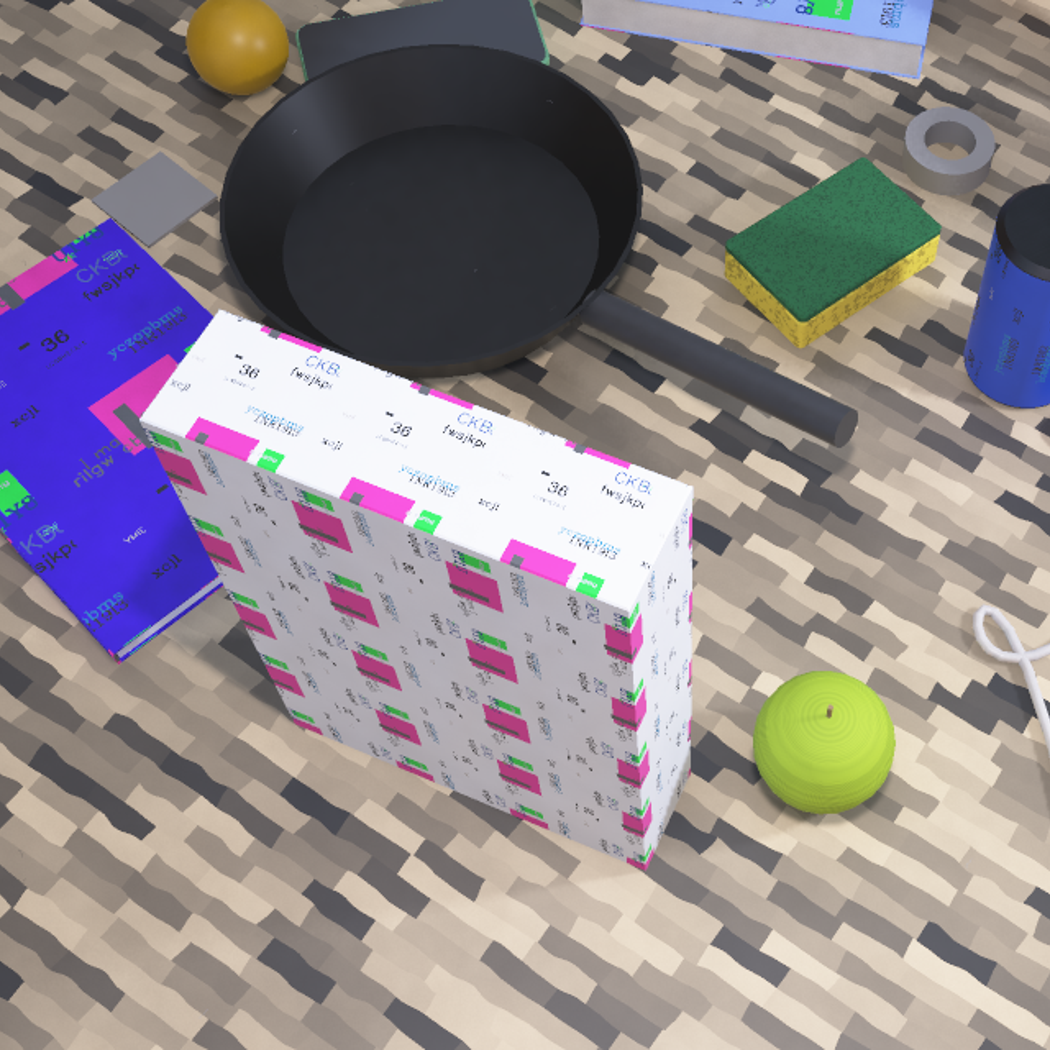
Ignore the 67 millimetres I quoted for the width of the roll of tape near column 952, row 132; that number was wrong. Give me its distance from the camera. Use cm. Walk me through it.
Physical span ≈ 5.5 cm
Edge pixels: (904, 142), (992, 160)
Span in the image = √((992 − 904)² + (160 − 142)²) = 90 px
Focal length ≈ 1660 px
Depth = focal length × physical span / span in the image = 1660 × 5.5 / 90 = 101.4 cm
